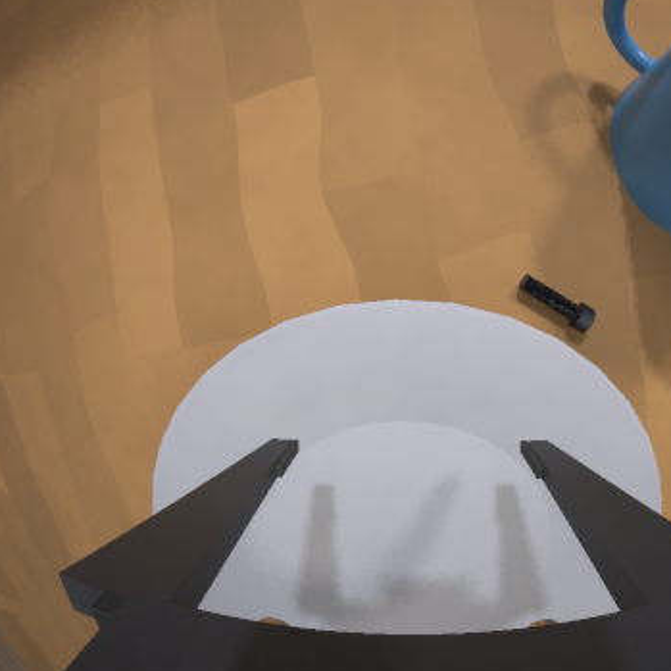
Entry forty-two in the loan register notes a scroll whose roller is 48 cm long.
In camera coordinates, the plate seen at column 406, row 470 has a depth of 19 cm.
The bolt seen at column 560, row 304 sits 16 cm from the camera.
